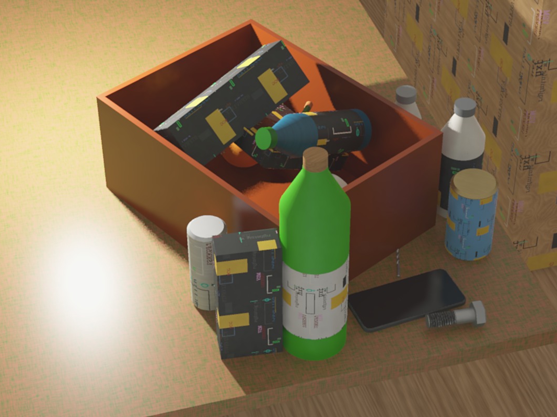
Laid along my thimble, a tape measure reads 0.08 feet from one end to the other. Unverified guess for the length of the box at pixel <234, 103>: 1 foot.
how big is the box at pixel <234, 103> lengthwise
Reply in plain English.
Probably 0.7 feet.
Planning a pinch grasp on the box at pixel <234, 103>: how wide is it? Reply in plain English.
About 0.3 feet.
